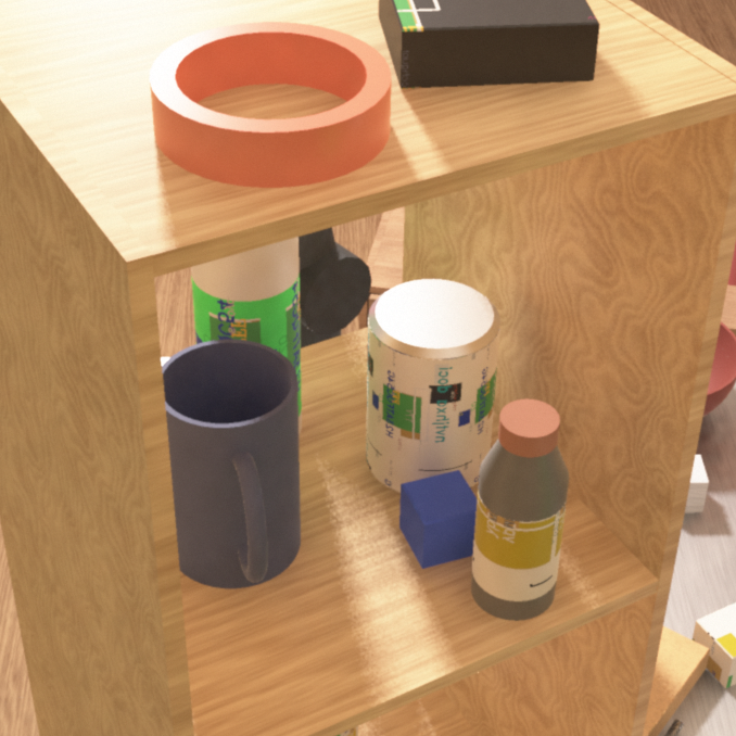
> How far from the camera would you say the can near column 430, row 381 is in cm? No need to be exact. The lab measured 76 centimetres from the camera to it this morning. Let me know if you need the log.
76 centimetres.
